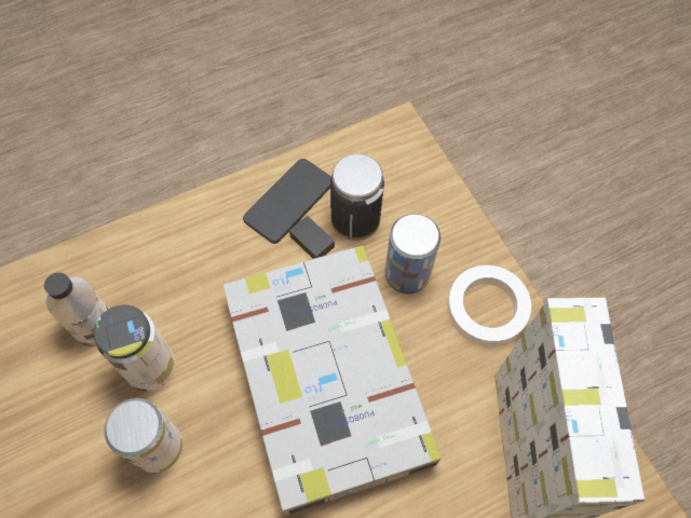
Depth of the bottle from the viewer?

869 millimetres

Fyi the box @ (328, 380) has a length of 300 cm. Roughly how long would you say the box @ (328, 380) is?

Roughly 305 millimetres. The 300 cm figure must have the wrong number or unit.

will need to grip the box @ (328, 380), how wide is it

198 millimetres

